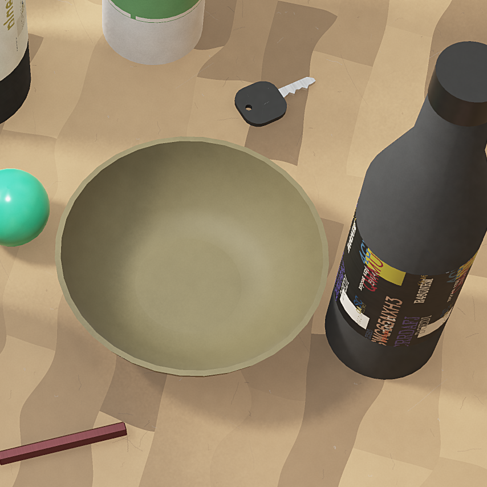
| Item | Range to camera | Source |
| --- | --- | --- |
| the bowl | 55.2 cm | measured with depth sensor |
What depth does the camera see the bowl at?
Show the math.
Depth: about 55.2 cm (from the question)
No estimate is needed, so the answer is 55.2 cm.
